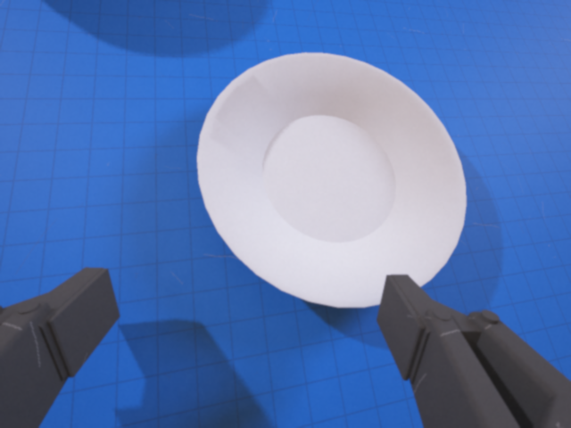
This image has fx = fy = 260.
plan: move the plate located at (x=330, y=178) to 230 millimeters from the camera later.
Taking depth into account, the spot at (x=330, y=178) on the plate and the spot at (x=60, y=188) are 134 millimeters apart.
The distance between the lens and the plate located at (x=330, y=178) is 147 millimeters.
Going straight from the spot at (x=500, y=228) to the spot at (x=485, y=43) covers 161 millimeters.
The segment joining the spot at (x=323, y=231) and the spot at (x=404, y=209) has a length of 48 millimeters.
